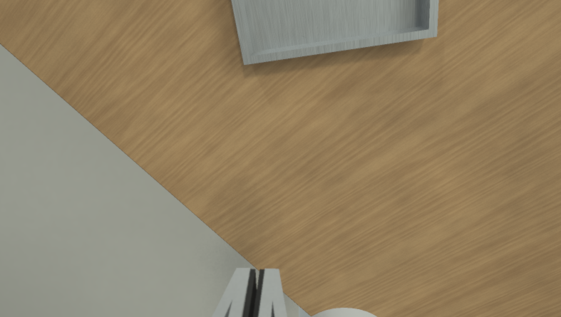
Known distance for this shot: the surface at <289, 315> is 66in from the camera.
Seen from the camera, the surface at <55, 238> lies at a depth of 60.6in.
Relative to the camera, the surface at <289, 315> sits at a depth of 66in.
